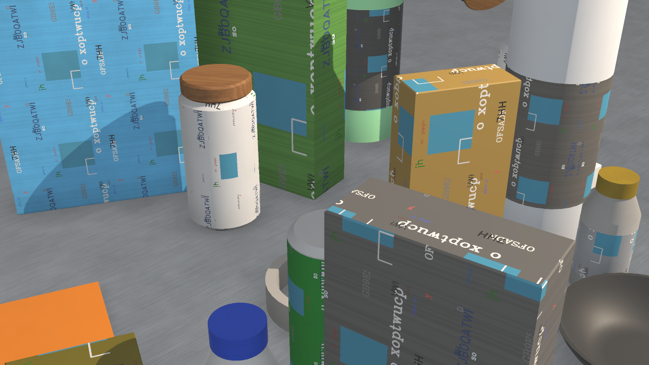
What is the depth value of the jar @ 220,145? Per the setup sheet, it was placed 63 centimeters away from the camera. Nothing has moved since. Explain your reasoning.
Depth = 63.0 cm (your figure)
There's nothing to calculate: the depth is 63.0 cm.
